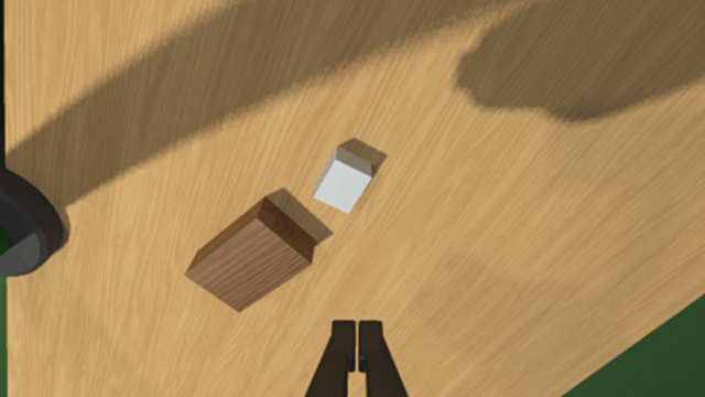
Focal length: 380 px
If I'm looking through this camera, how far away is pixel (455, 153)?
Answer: The z-distance from the camera to pixel (455, 153) is 24 cm.
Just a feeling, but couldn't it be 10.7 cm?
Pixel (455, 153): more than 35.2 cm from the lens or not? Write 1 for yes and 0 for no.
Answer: 0
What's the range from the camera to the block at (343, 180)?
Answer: The range from the camera to the block at (343, 180) is 22.9 cm.
